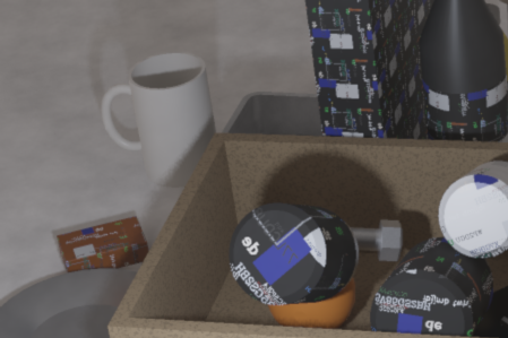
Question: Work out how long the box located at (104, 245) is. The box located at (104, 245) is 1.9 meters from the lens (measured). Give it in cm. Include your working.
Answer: Distance ≈ 190.0 cm, as given
Edge pixels: (62, 257), (145, 237)
Size in the image = √((145 − 62)² + (257 − 237)²) = 85 px
Focal length ≈ 2050 px
Real size = distance × size in the image ÷ focal length = 190.0 × 85 ÷ 2050 = 7.9 cm
